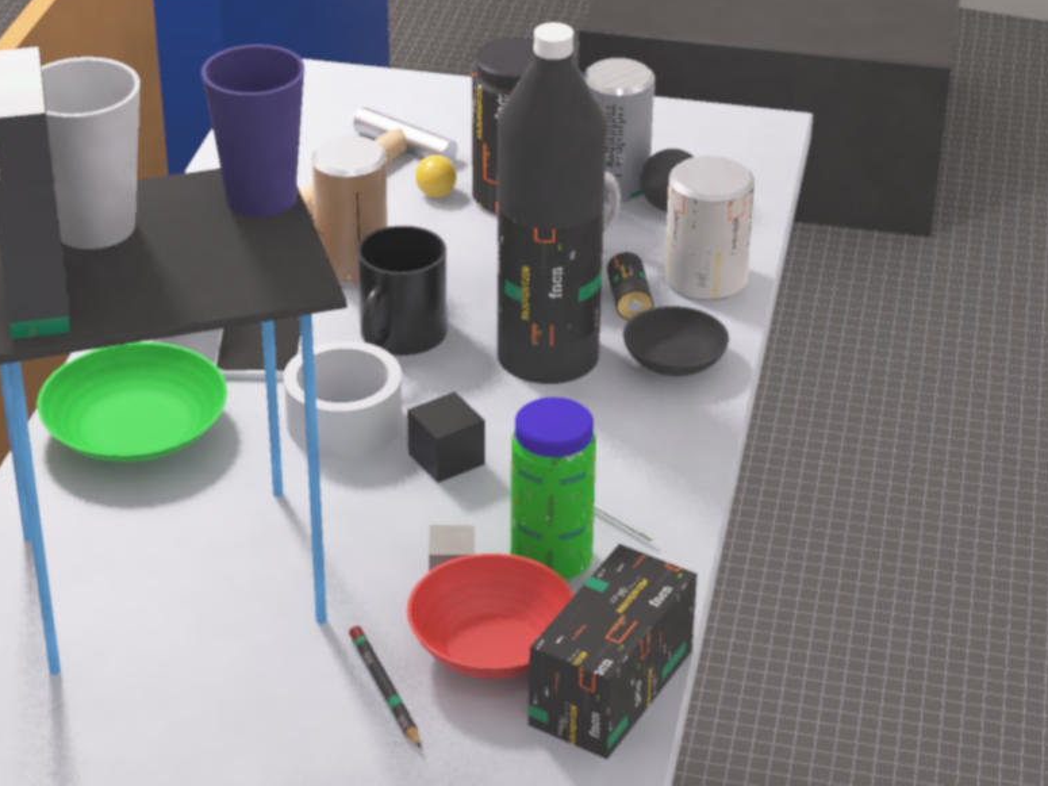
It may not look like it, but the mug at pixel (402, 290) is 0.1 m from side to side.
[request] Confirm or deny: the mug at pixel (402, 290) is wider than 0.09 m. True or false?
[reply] True.
